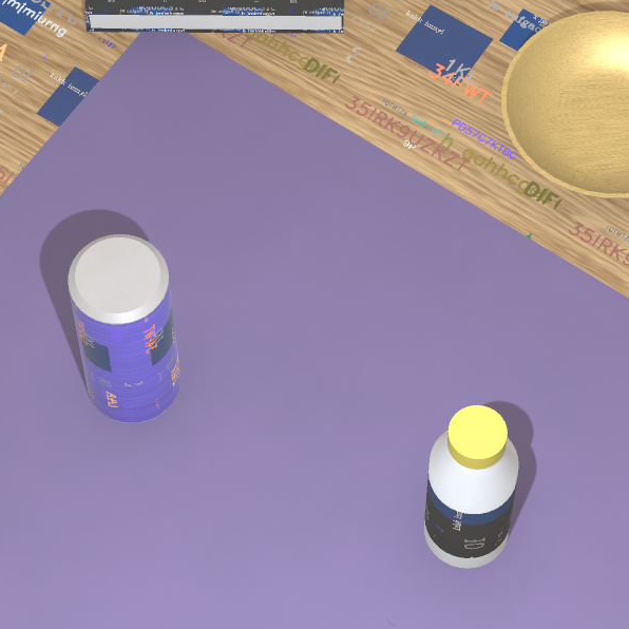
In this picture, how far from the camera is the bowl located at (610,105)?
Approximately 5.3 ft.
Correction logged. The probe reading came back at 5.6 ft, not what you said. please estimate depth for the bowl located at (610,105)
5.6 ft.
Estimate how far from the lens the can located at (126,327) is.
Approximately 4.9 ft.
